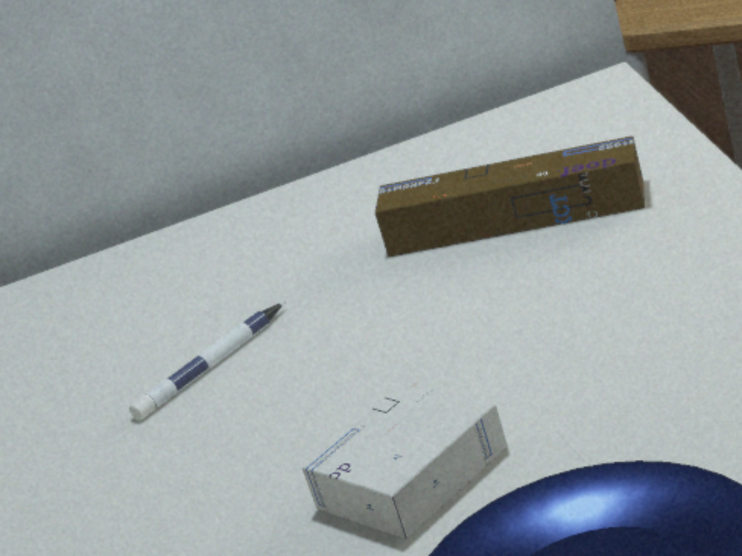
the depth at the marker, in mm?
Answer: 1397 mm
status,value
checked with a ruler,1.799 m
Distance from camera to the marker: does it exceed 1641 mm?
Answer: yep
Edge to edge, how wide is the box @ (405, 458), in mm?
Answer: 140 mm
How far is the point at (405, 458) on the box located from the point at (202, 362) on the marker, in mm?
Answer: 331 mm
